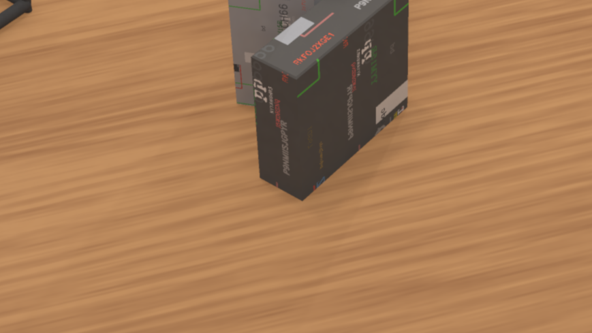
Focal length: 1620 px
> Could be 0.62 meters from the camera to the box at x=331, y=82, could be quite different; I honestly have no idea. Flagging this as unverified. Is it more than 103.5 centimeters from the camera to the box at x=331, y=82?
Nope.
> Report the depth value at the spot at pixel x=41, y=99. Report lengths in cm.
83
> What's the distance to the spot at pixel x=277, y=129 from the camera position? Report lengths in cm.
74.7
